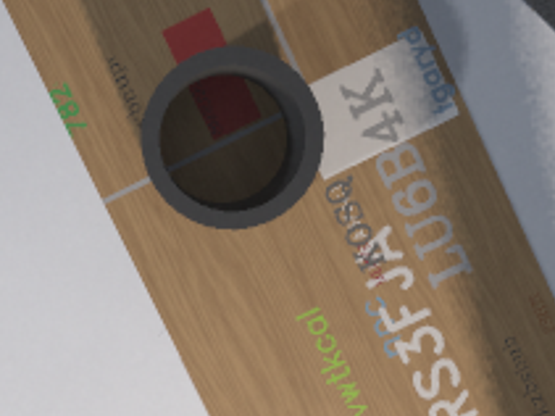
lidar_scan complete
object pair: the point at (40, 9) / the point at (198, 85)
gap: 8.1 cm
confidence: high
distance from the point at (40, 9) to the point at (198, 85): 8.1 cm
